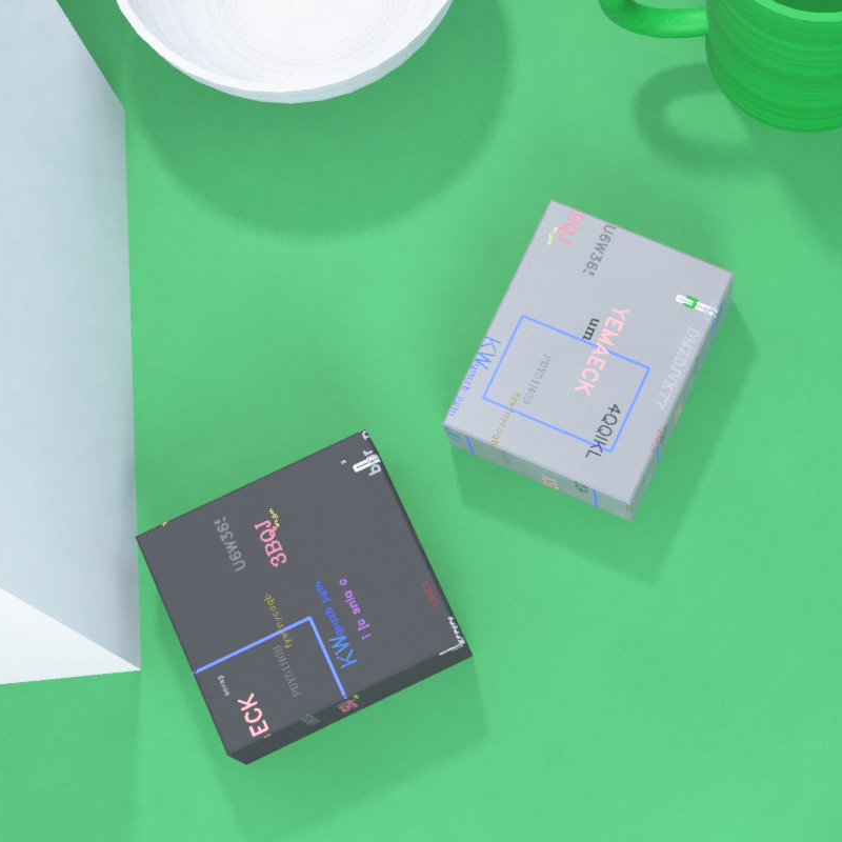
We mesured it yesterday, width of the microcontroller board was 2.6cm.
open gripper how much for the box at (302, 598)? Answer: ~8cm
